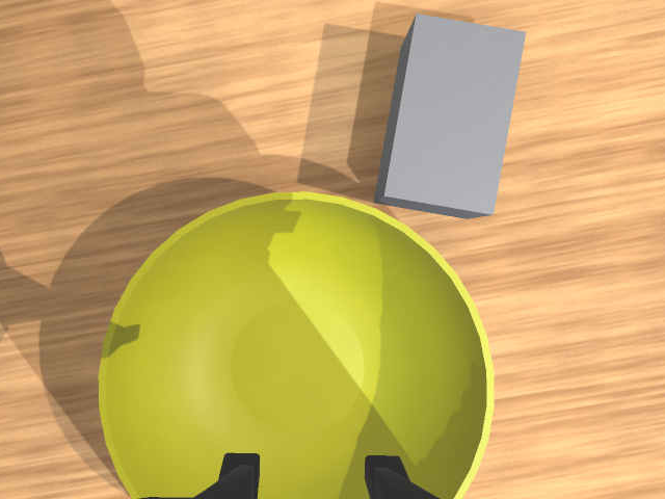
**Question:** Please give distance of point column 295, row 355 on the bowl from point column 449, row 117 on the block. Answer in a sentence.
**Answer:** The vector from point column 295, row 355 on the bowl to point column 449, row 117 on the block has a length of 131 mm.

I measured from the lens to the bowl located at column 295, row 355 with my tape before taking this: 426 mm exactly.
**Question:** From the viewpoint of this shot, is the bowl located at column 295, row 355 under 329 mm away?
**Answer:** no

